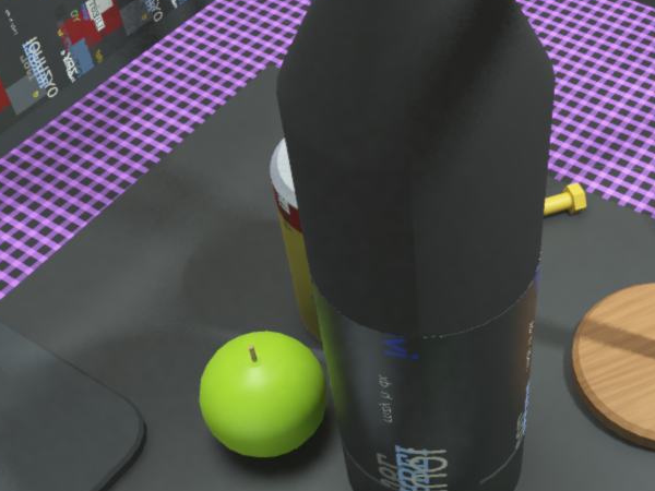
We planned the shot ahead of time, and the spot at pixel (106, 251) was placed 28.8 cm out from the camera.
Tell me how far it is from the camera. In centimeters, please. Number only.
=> 28.8
